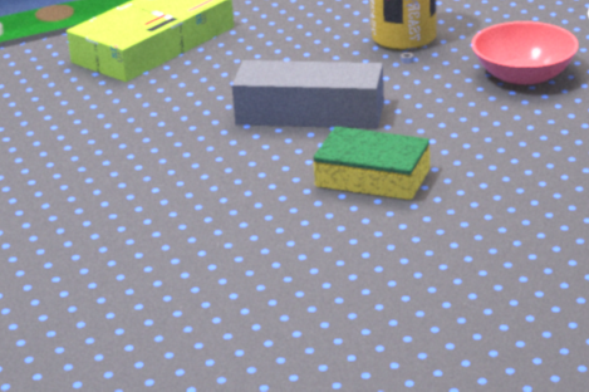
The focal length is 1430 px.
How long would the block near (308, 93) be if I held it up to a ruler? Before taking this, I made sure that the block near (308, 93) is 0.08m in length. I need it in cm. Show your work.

Actual size ≈ 8.0 cm, as given
There's nothing to calculate: the length is 8.0 cm.
